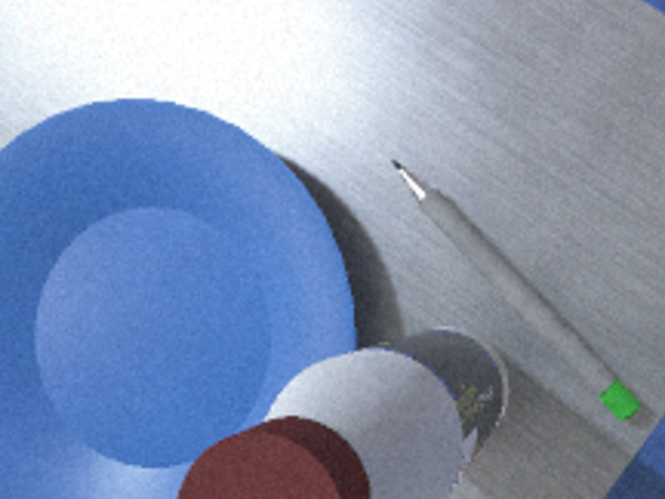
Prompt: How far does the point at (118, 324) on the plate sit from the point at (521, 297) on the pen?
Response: 16.6 centimeters

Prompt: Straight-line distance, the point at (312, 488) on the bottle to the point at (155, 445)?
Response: 19.4 centimeters

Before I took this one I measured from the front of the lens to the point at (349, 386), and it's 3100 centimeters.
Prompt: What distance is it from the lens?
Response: 3100 centimeters can't be right. It looks like about 14.1 centimeters.

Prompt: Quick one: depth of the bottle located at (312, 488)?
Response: 11 centimeters

